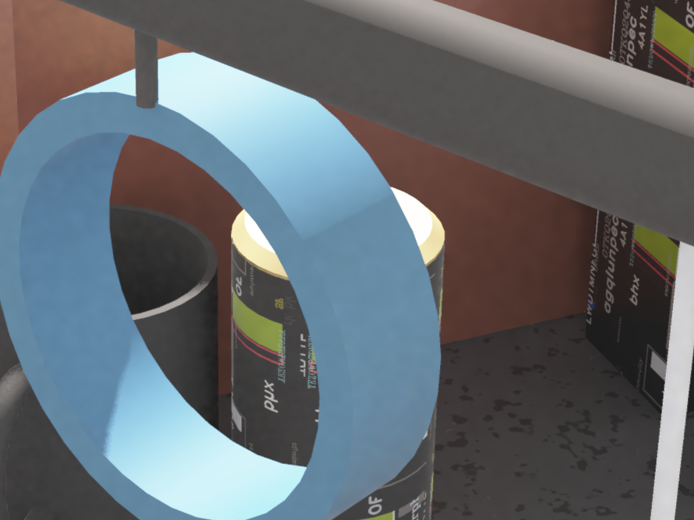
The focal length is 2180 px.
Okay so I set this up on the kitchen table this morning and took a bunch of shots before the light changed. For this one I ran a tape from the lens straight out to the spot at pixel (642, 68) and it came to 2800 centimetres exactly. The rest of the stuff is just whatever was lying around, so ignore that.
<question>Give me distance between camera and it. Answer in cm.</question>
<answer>2800 centimetres can't be right. It looks like about 77.7 centimetres.</answer>
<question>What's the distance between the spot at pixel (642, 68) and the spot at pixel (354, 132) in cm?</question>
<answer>Around 10.5 centimetres</answer>
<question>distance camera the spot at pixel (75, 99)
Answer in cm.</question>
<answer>Around 38.8 centimetres</answer>
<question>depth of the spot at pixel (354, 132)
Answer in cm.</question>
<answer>Around 78.6 centimetres</answer>
